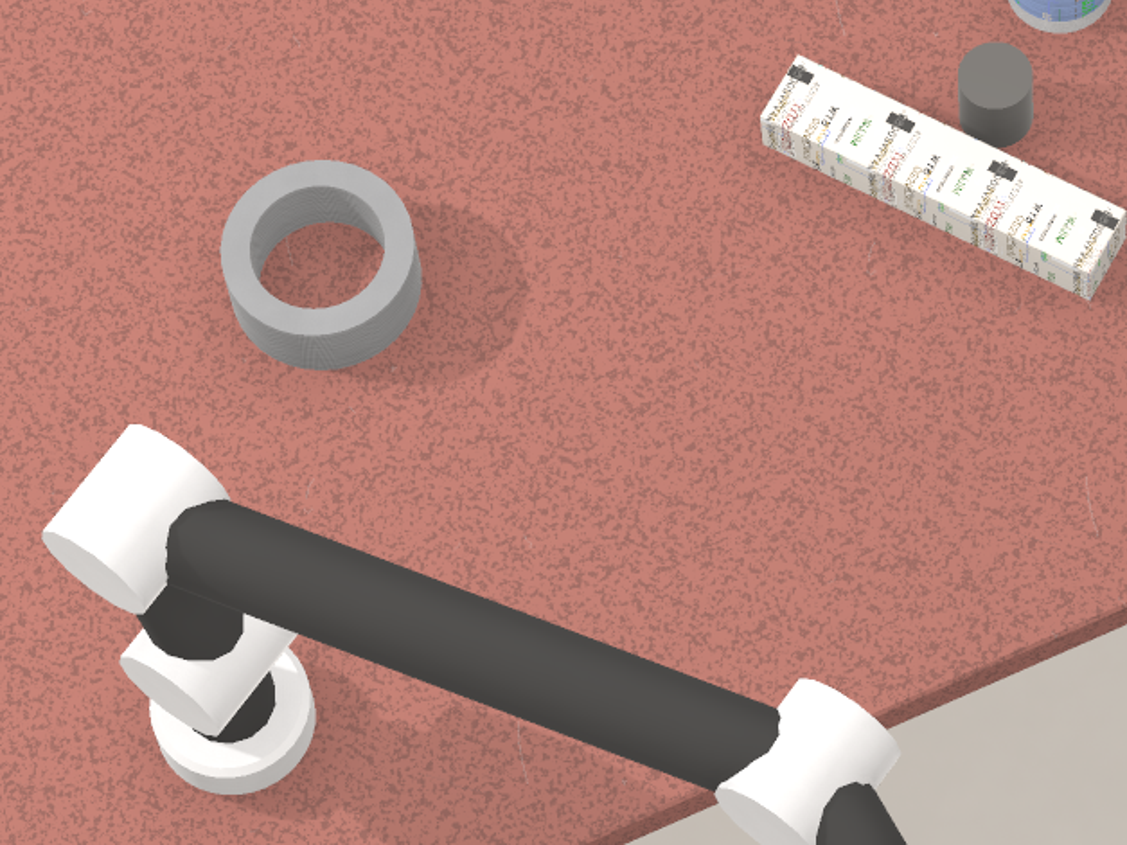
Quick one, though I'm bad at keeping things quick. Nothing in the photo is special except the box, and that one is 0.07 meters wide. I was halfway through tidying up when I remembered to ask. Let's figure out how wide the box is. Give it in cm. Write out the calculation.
Actual span ≈ 7.0 cm (given)
So the width is 7.0 cm.
